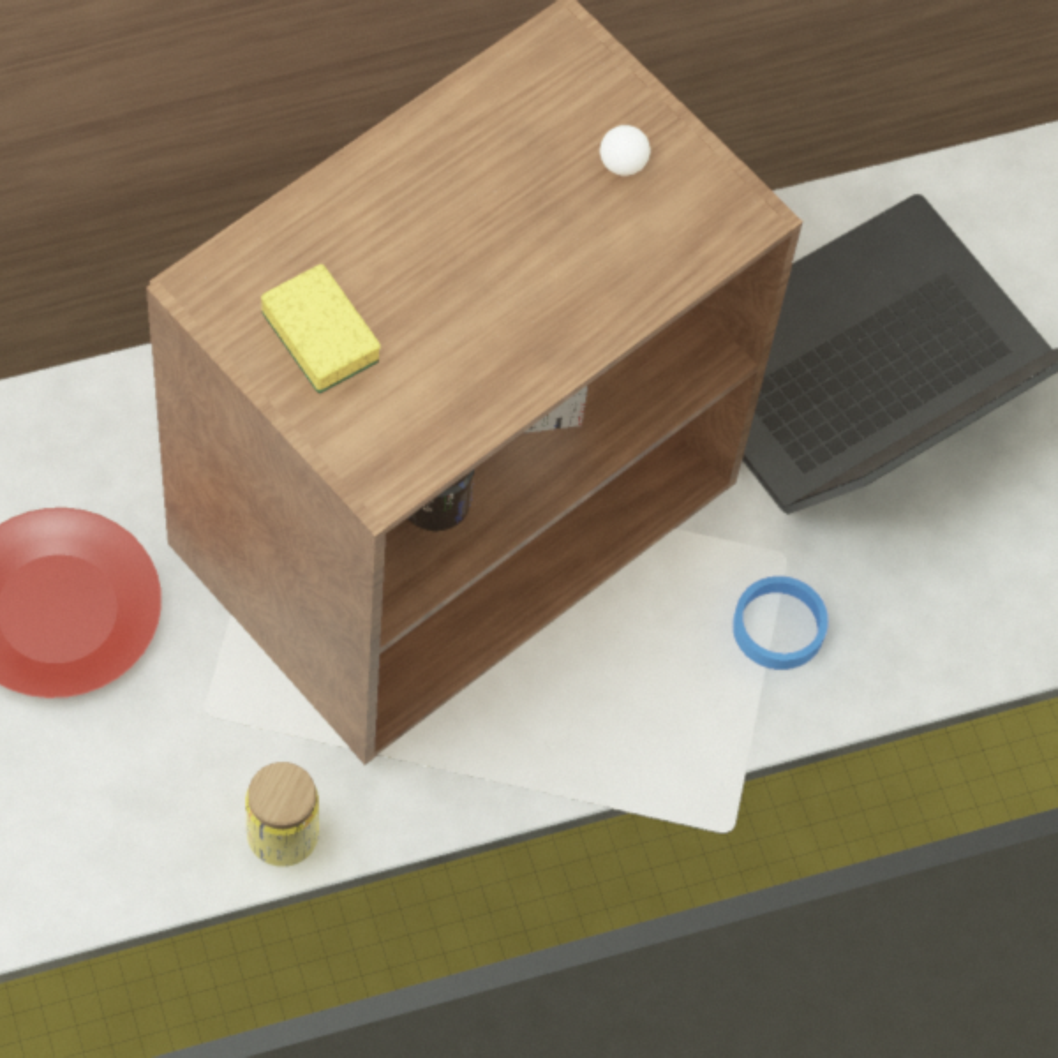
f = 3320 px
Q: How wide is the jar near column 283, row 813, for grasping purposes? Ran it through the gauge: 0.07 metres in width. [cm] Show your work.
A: True size ≈ 7.0 cm (as stated)
Answer: 7.0 cm
